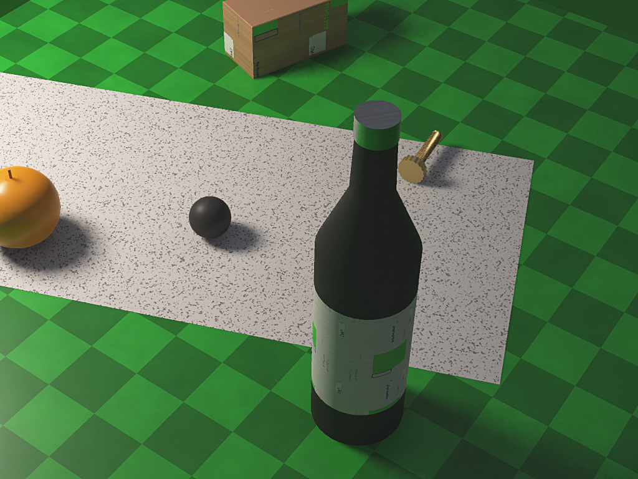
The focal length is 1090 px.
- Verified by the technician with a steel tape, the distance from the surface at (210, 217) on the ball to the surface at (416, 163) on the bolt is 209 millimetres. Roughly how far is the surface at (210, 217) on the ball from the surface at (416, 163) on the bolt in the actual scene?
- 209 millimetres.
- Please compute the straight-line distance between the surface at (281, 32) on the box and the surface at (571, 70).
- Around 323 millimetres.
